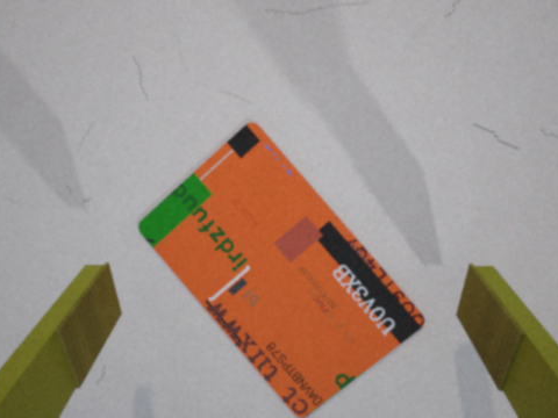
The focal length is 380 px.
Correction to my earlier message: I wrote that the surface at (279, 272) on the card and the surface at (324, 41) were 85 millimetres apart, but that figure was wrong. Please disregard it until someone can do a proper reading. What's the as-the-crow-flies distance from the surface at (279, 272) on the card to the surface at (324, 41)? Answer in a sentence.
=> I'd say 75 millimetres.
